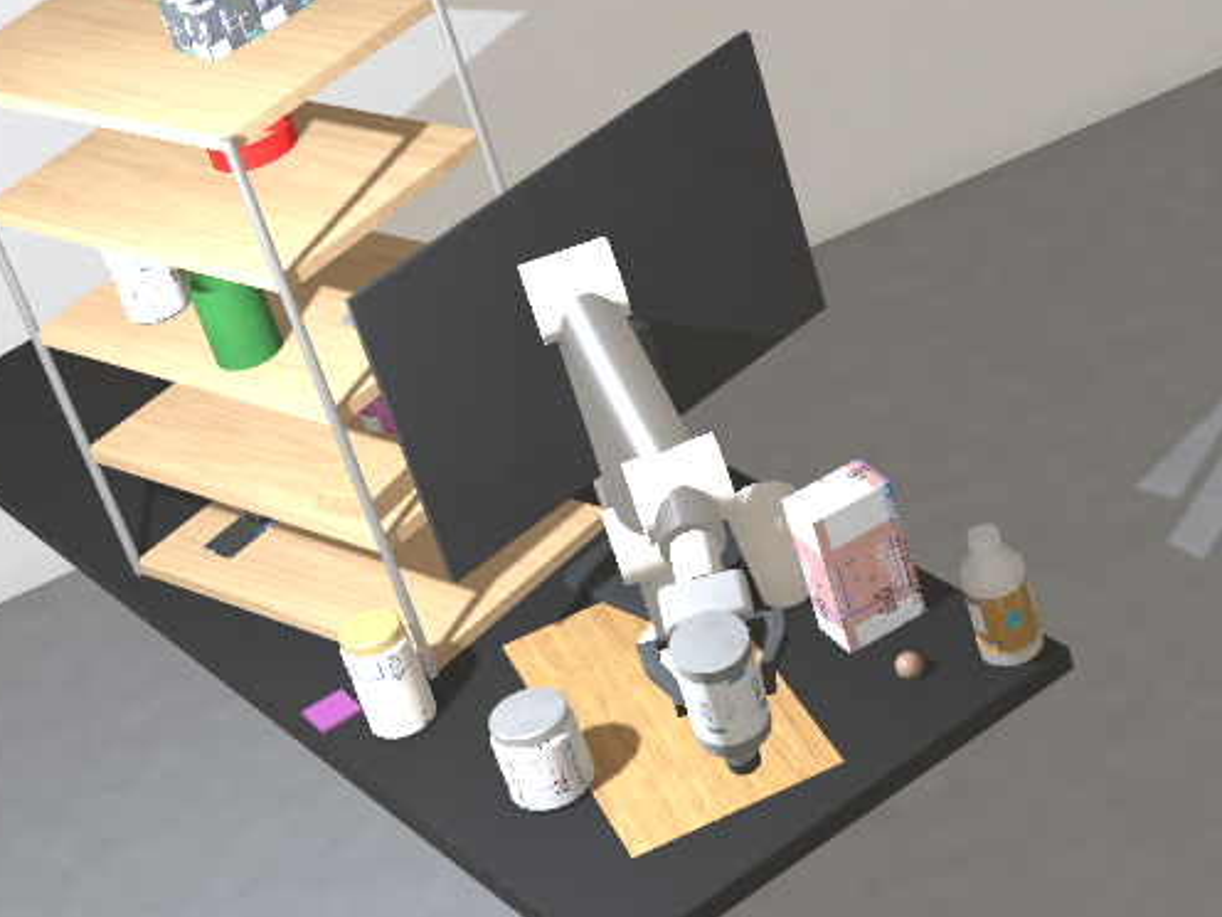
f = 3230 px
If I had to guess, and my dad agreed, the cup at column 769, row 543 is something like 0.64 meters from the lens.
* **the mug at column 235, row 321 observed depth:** 3.31 meters
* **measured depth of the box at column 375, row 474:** 3.35 meters
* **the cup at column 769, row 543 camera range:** 3.27 meters
